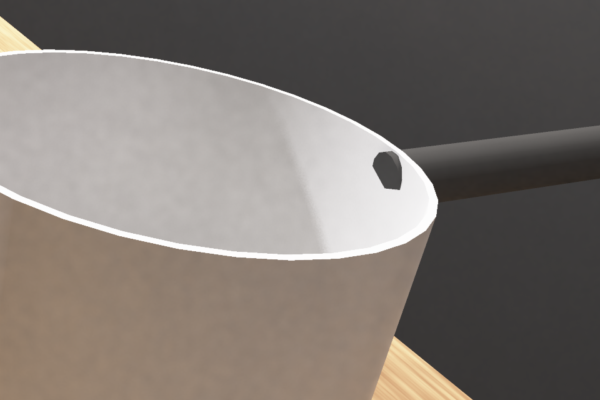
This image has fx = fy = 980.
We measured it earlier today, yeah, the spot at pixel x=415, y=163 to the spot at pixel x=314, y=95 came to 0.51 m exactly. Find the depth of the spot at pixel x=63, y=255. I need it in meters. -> About 0.205 m
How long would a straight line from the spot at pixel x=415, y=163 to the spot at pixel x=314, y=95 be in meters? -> 0.51 m
